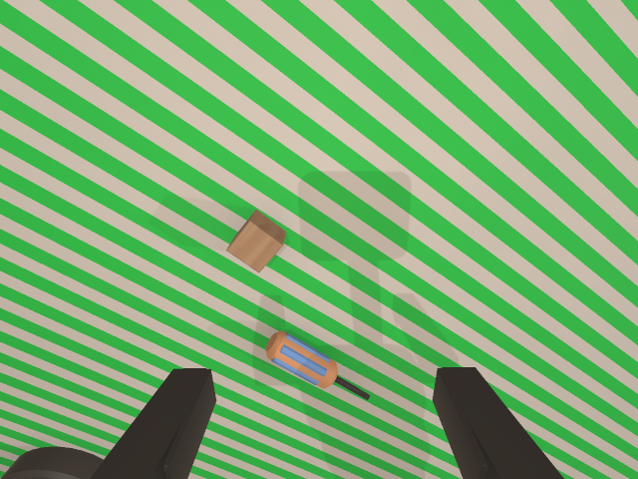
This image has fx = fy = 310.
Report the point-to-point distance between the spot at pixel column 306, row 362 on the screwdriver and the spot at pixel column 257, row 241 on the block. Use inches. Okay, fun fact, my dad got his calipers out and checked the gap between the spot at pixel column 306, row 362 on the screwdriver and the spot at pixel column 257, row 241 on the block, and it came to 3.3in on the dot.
It comes to 3.3in.
